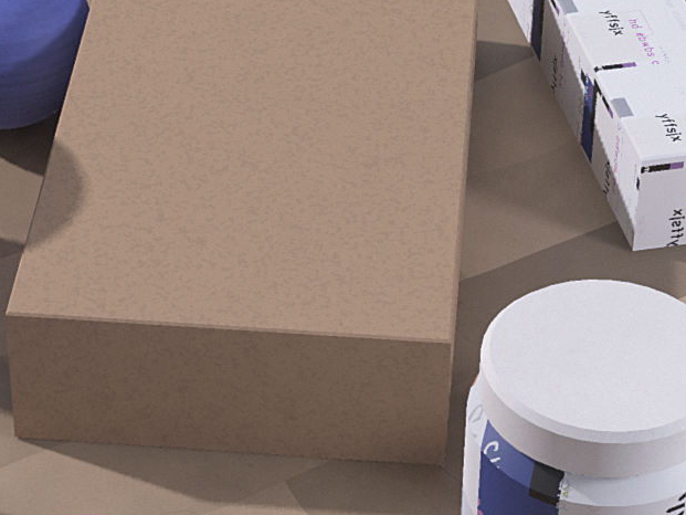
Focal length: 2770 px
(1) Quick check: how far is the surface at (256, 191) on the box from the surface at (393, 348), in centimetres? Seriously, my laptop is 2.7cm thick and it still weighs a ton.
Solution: Around 8.4 cm.
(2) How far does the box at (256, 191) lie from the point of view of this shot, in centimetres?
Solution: Around 88.9 cm.
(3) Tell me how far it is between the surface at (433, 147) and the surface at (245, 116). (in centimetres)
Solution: Around 6.4 cm.
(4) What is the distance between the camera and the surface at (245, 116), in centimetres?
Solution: Around 92.1 cm.
